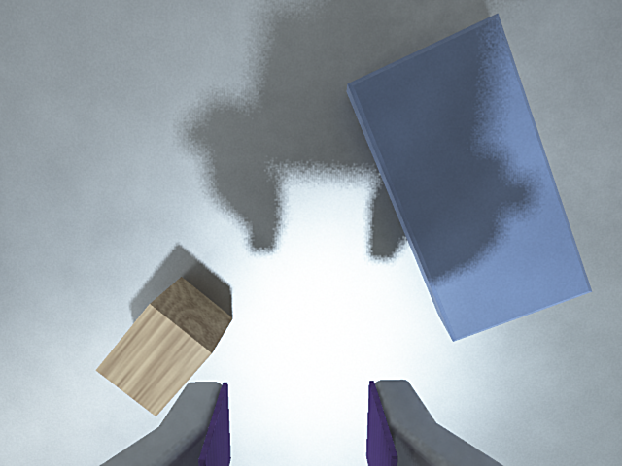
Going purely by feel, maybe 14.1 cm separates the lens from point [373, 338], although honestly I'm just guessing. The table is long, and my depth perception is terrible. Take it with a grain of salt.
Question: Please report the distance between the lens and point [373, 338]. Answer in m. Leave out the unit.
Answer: 0.178

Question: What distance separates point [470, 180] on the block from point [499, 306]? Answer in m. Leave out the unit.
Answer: 0.044

